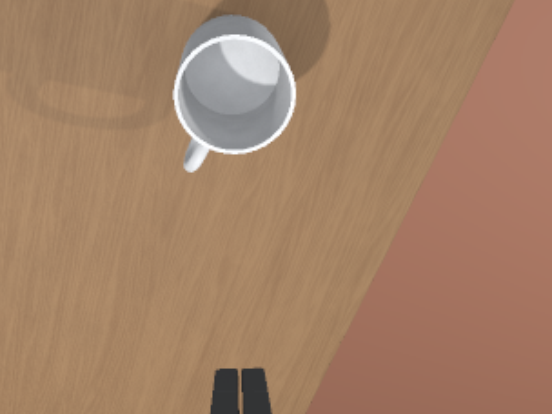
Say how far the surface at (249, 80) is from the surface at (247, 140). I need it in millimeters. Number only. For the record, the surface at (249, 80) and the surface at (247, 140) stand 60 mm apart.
60
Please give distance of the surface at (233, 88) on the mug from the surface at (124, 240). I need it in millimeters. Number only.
155
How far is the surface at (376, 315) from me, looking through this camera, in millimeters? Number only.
1540
